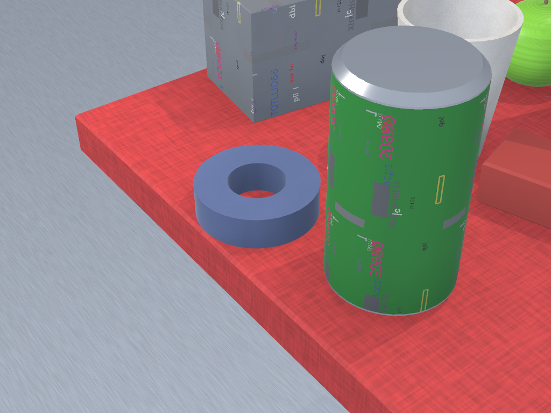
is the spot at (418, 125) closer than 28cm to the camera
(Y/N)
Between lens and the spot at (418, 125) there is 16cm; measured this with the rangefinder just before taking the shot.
Y
